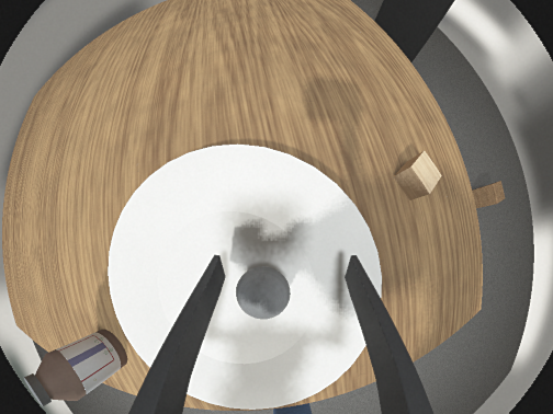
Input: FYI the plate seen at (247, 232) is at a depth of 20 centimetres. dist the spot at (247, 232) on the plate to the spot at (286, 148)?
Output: about 10.8 centimetres
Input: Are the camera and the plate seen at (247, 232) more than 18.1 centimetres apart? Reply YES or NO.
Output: YES
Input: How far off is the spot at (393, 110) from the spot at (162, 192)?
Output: about 34.2 centimetres
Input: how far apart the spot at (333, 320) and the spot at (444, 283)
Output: about 19.2 centimetres
